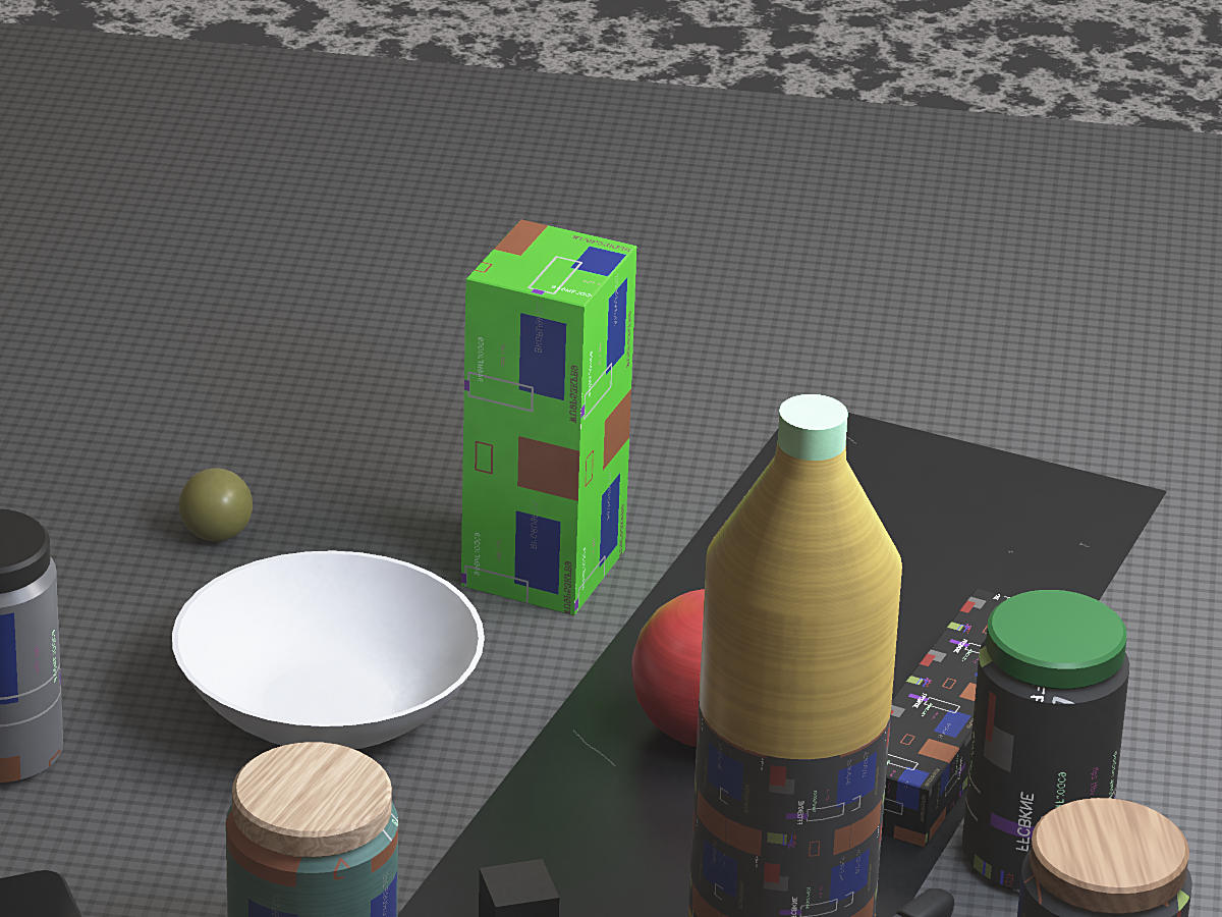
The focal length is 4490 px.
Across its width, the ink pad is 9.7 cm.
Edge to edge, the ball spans 4 cm.
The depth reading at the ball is 241 cm.
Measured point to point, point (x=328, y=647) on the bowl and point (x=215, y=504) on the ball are 12 cm apart.
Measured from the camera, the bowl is 235 cm away.
